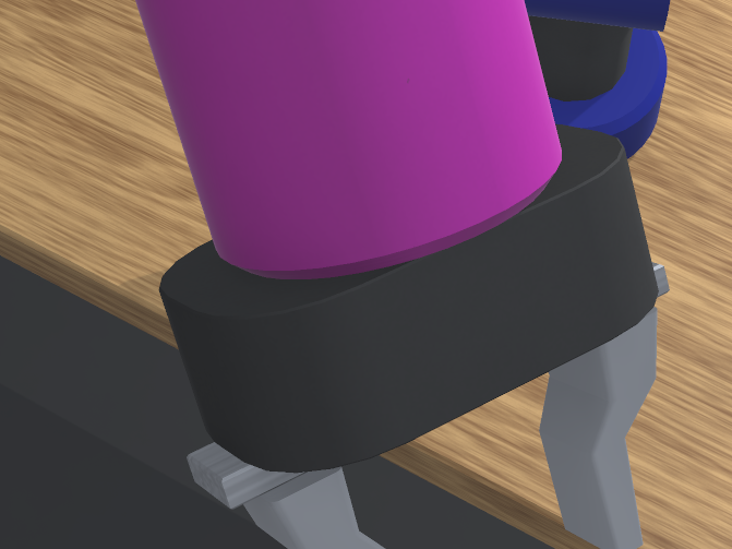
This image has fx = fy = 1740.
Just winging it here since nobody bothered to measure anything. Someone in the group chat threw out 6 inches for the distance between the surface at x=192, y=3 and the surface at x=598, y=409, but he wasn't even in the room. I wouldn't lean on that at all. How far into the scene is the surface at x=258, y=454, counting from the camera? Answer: ~11.3 inches
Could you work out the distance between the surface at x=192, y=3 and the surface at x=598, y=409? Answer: ~4.4 inches
